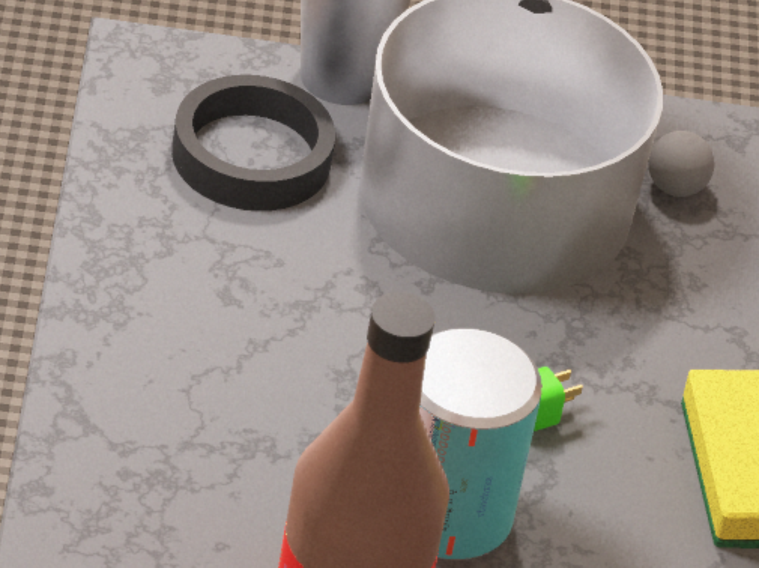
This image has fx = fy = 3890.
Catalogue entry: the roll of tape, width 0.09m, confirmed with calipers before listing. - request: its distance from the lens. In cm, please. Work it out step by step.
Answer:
Actual size ≈ 9.0 cm, as given
Edge pixels: (175, 133), (333, 152)
Size in the image = sqrt((333 - 175)^2 + (152 - 133)^2) = 159 px
Depth = focal length * actual size / size in the image = 3890 * 9.0 / 159 = 220.2 cm
